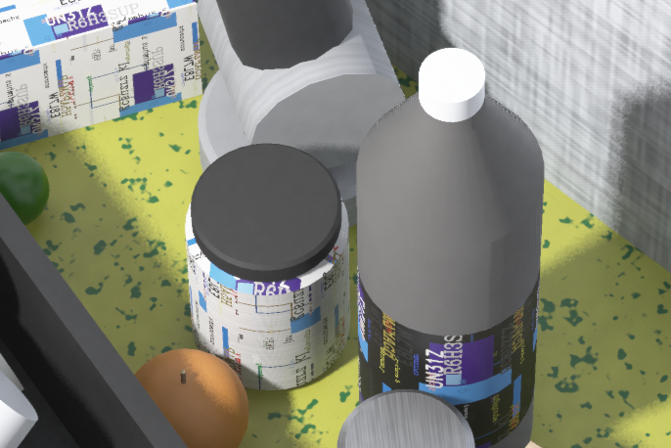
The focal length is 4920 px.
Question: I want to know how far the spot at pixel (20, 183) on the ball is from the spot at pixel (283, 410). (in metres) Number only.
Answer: 0.18

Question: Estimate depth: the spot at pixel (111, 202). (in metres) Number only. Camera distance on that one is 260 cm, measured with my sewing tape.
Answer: 2.6

